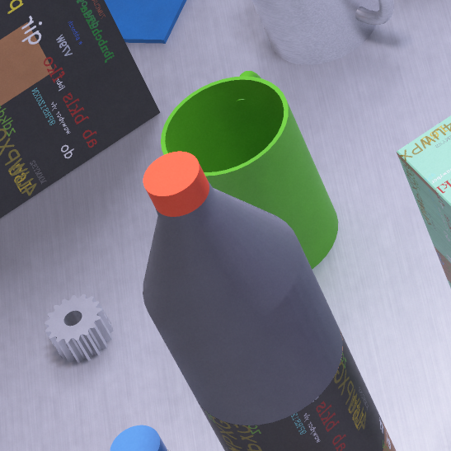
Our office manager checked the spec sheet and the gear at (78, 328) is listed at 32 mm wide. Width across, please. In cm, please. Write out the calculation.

True span = 3.2 cm (from the question)
There's nothing to calculate: the width is 3.2 cm.
